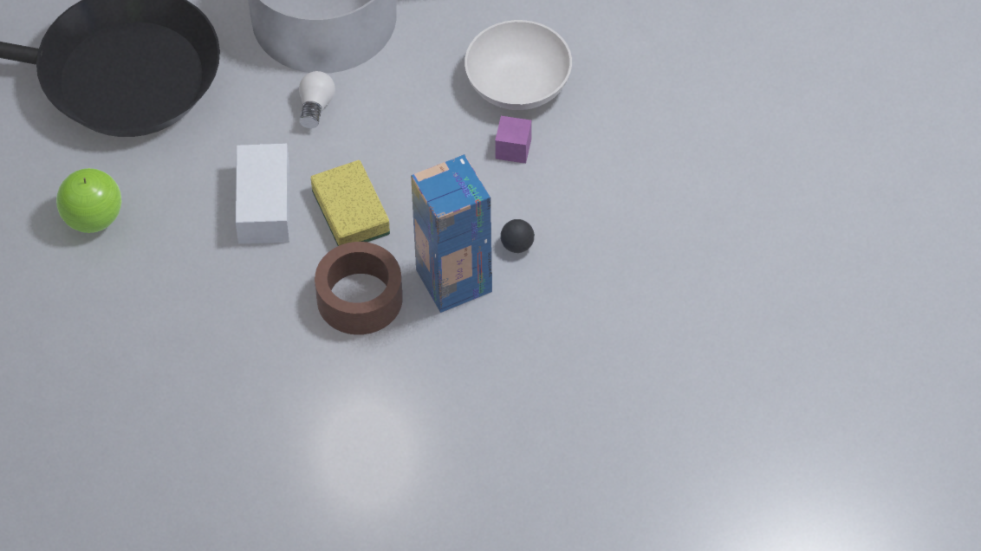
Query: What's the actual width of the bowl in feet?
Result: 0.5
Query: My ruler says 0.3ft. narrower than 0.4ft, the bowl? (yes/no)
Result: Yes.
